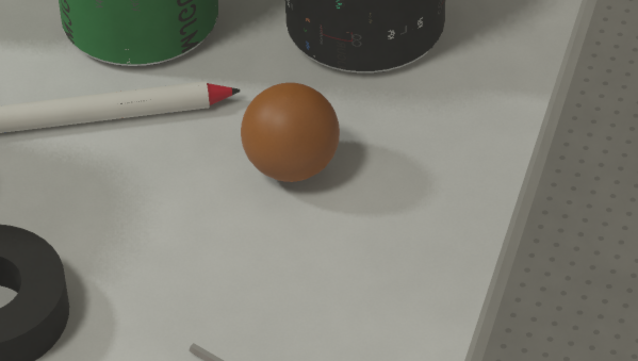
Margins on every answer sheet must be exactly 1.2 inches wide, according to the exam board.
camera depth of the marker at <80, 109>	39 inches.
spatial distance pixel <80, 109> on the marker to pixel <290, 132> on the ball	4 inches.
